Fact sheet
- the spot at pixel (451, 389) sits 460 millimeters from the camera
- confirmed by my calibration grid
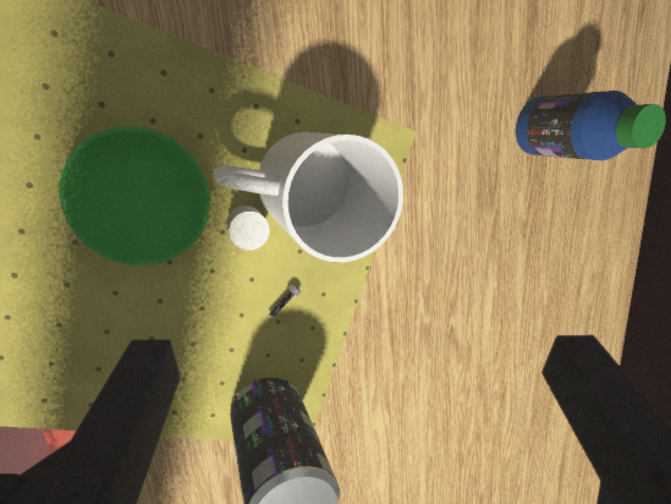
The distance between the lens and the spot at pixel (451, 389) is 460 millimeters.
